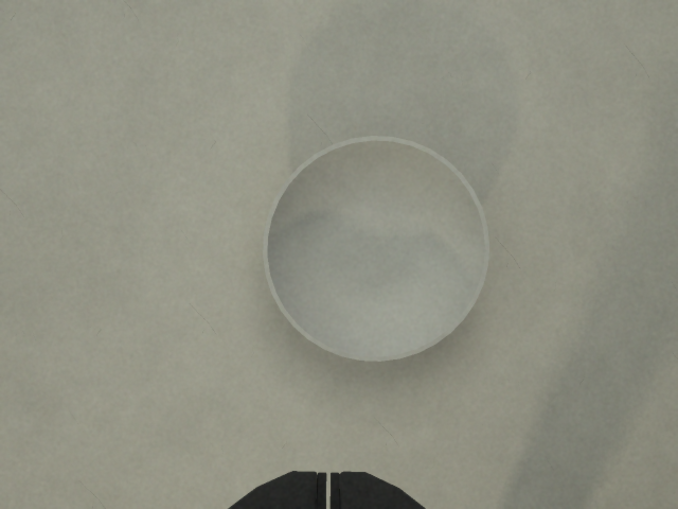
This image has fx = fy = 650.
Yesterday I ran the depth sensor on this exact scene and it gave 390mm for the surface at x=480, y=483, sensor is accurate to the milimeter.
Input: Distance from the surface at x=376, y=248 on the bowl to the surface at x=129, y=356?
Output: 157mm
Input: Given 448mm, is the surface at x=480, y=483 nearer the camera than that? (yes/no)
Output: yes
